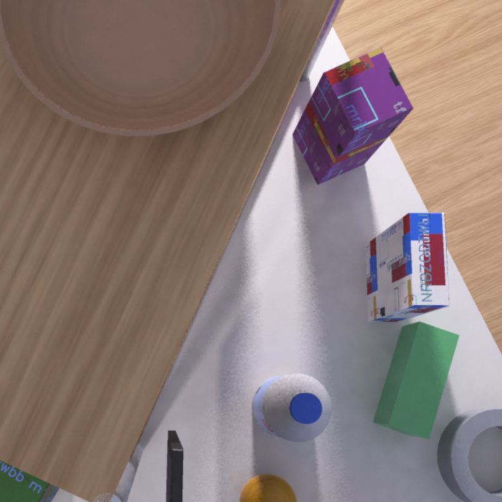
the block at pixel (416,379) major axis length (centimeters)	12.2
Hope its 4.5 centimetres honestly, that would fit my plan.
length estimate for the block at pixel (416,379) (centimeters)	12.2
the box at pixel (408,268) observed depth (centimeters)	83.6
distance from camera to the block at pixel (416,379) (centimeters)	91.8
